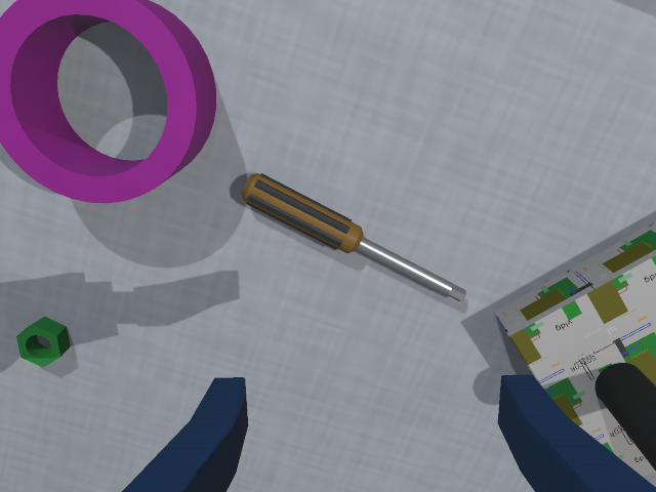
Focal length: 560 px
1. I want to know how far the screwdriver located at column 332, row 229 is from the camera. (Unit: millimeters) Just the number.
323
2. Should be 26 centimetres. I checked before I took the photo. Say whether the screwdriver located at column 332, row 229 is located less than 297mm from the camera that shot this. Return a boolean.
true
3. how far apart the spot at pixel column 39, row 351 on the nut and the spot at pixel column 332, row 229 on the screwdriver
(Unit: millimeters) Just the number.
168
